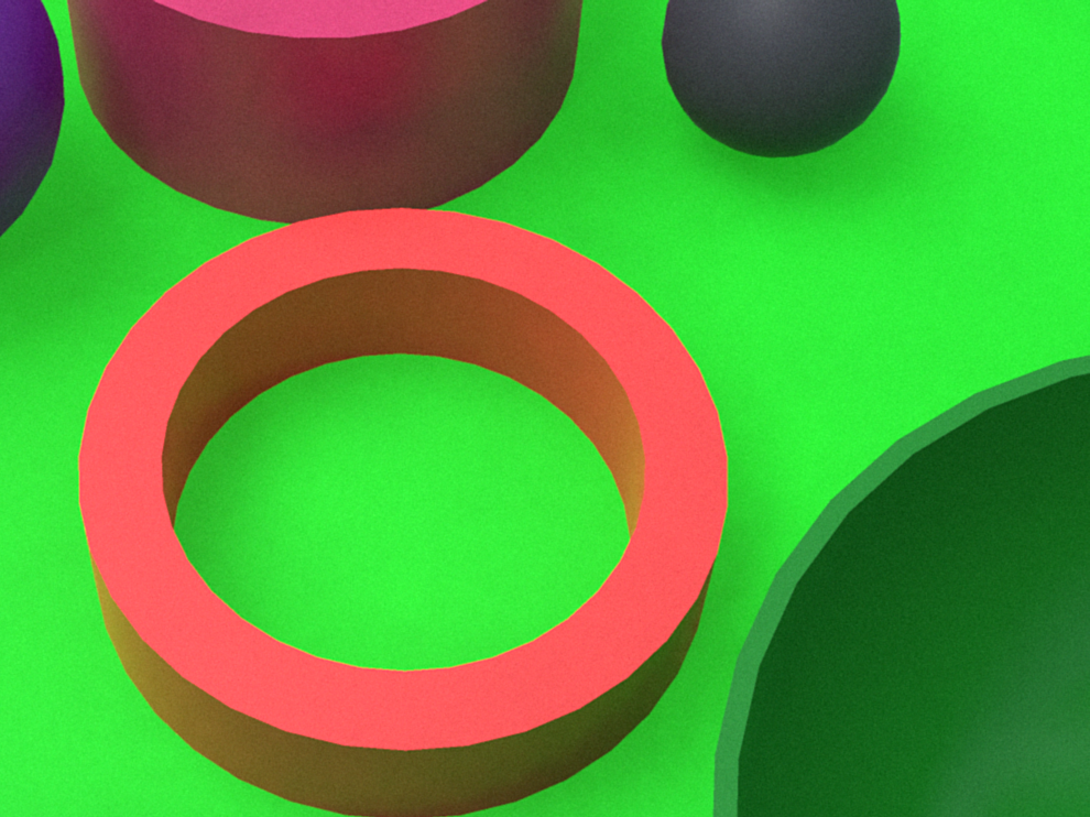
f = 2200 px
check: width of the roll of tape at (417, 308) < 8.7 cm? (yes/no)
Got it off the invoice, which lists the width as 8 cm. Yes
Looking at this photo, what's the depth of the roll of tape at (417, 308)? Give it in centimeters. 30
